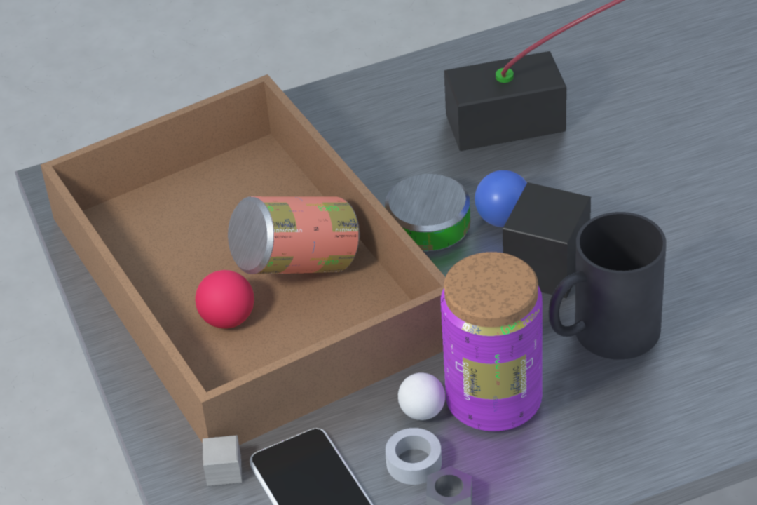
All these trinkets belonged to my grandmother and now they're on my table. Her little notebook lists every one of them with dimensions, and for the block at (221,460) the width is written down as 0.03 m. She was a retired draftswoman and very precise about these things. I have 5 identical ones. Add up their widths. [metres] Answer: 0.15 m.
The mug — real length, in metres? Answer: 0.12 m.
